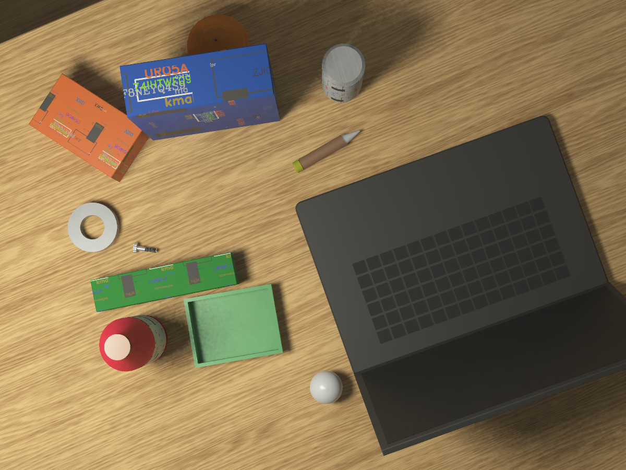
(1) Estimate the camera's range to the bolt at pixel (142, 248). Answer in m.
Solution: 1.57
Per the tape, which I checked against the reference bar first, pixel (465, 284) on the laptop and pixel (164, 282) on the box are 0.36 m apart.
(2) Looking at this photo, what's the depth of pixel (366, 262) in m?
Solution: 1.43
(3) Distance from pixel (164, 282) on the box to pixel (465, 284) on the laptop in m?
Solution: 0.36
